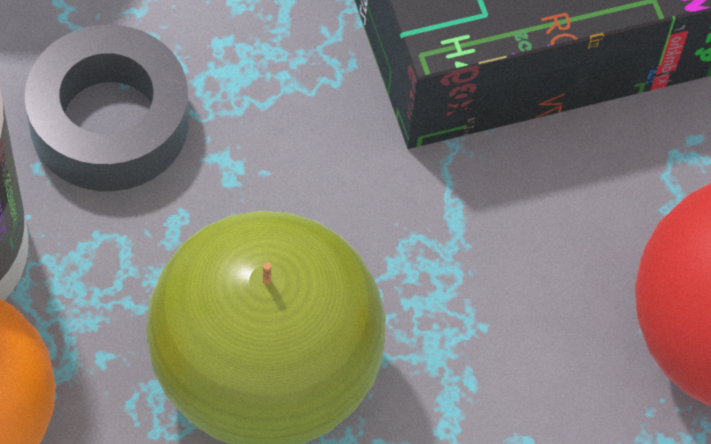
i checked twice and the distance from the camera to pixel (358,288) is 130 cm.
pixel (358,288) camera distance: 130 cm.
